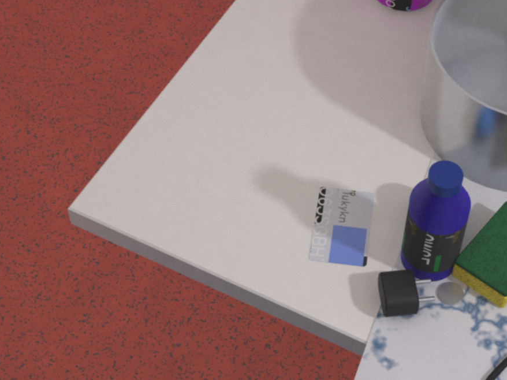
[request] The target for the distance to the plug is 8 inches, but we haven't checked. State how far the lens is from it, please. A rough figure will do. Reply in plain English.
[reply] Maybe 38 inches.
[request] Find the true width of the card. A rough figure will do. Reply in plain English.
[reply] About 2 inches.
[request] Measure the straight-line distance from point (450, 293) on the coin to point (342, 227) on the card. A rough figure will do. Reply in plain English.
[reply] Roughly 5 inches.
